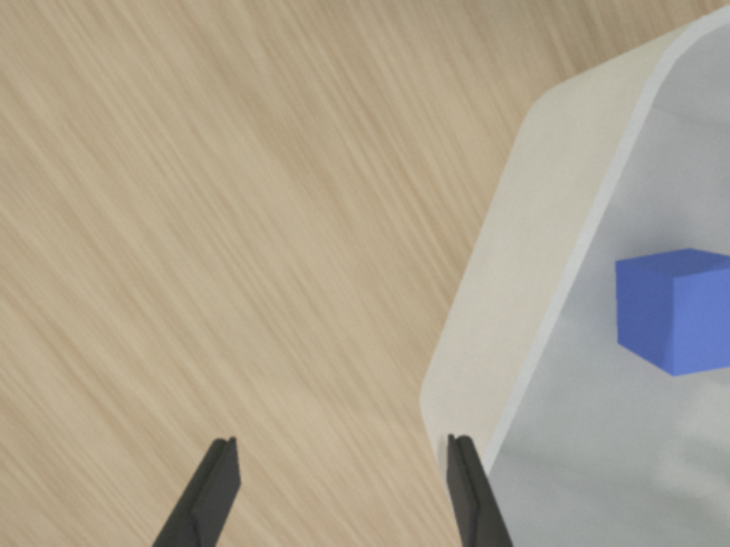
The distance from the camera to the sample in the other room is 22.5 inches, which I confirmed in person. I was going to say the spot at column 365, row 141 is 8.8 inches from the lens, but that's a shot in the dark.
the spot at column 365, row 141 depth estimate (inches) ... 7.8
